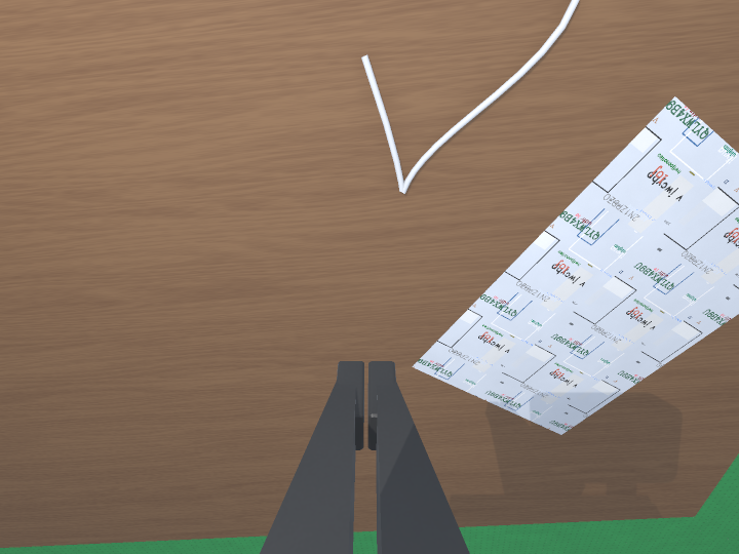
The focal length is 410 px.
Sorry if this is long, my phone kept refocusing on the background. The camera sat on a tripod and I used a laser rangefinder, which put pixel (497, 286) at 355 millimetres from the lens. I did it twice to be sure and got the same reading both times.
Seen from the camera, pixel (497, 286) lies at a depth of 355 millimetres.
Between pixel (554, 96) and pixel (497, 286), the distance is 153 millimetres.
